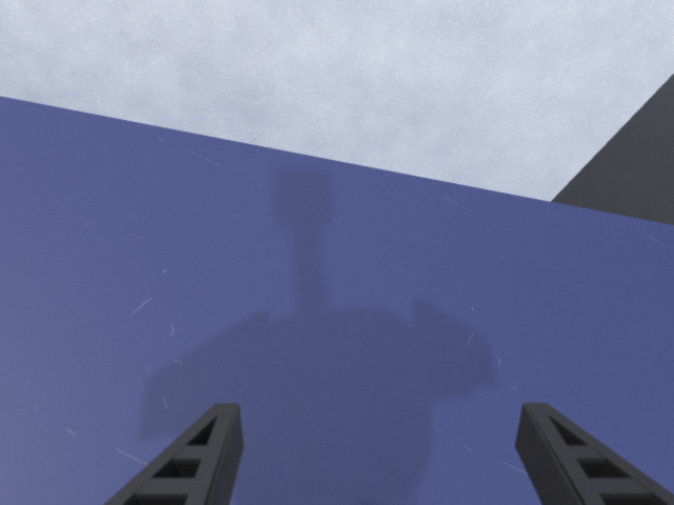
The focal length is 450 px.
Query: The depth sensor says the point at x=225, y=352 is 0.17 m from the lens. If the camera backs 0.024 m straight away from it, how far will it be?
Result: 0.194 m
